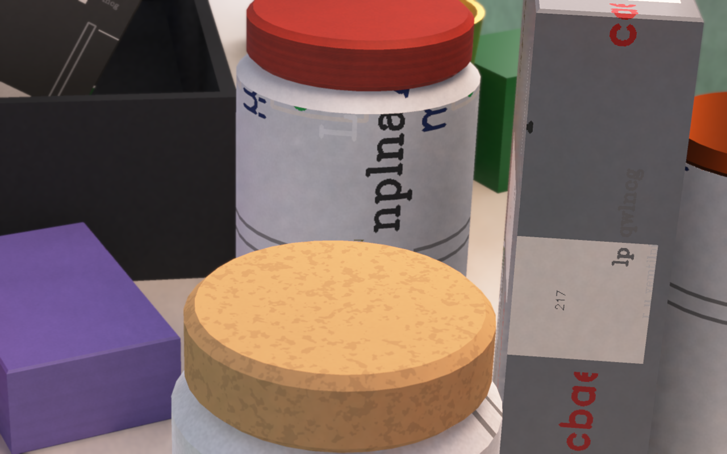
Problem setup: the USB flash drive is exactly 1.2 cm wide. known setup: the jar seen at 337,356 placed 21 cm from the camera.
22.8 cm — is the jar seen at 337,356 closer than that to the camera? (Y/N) Y
